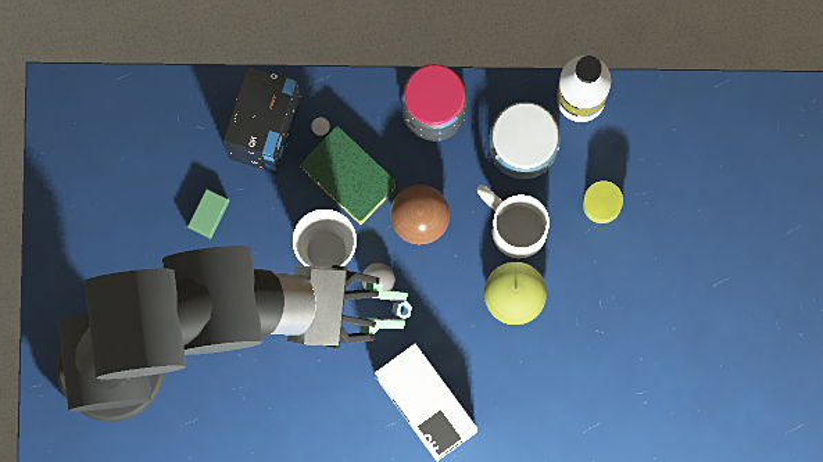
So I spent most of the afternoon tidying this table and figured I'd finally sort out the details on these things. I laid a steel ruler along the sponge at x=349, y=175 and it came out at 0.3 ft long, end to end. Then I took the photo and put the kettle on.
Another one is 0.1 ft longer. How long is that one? Going by the figure you gave, it's 0.4 ft.
